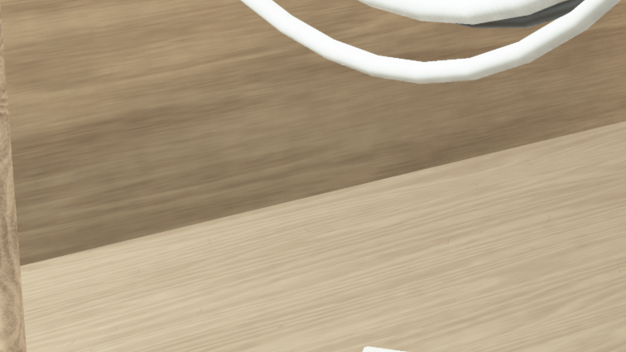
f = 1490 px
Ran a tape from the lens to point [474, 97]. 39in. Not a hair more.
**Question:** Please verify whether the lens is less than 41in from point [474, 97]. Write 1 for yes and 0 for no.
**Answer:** 1

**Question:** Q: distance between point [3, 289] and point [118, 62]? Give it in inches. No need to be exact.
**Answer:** I get 14in.

